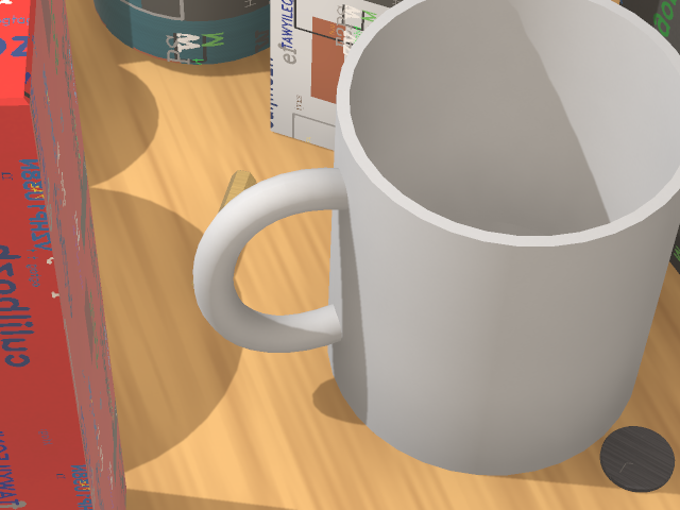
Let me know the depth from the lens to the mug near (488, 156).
Estimated at 49.5 centimetres.

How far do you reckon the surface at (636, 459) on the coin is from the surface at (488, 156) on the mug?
That's roughly 9.2 centimetres.

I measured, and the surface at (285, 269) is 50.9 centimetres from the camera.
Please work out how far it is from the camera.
That's 50.9 centimetres.

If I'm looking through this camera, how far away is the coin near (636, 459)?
The depth is 47.1 centimetres.

